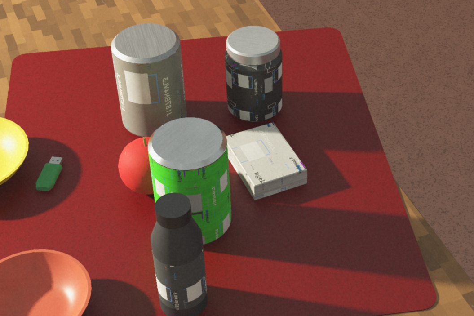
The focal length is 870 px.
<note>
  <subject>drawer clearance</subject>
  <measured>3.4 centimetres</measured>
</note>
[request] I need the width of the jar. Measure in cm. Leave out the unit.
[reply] 6.3
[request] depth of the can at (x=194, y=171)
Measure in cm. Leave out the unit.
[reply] 78.4
